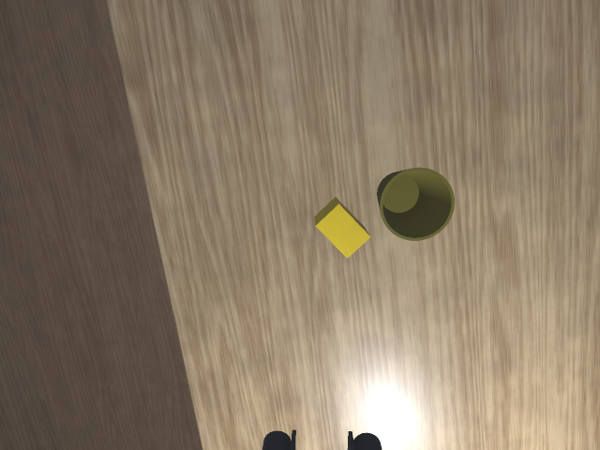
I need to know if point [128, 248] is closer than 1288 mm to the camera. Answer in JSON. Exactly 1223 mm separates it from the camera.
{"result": true}
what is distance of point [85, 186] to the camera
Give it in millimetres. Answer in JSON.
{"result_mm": 1185}
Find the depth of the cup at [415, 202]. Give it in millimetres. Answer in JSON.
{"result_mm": 410}
